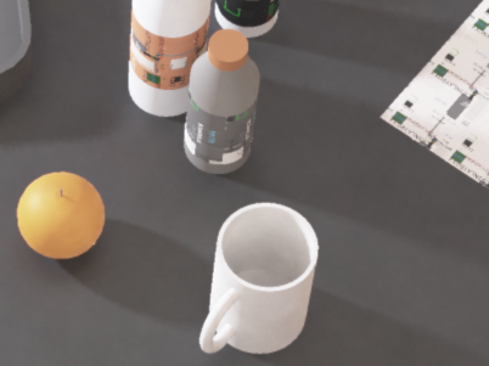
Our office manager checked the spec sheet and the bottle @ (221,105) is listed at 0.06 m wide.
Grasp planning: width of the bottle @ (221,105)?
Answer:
0.06 m.
